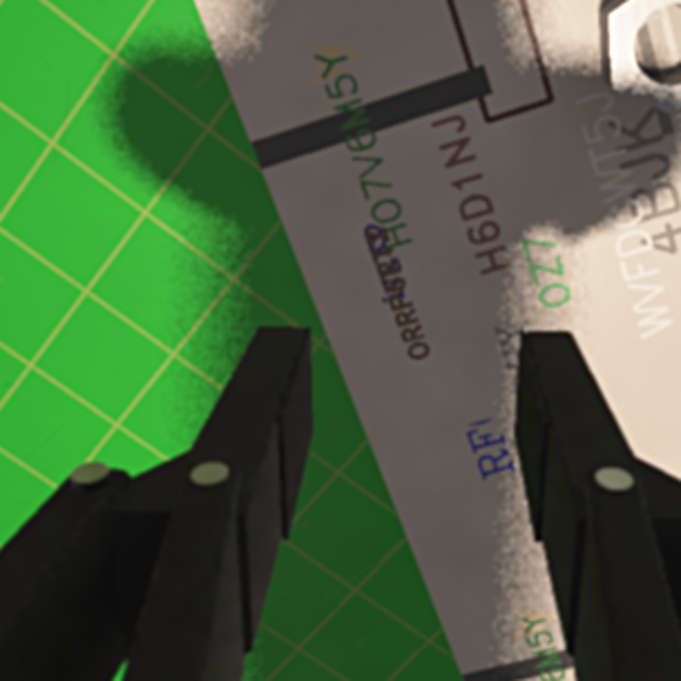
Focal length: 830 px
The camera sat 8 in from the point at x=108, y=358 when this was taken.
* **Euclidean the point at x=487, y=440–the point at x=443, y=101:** 3 in
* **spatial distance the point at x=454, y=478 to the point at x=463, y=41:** 4 in
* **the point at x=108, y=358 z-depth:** 8 in
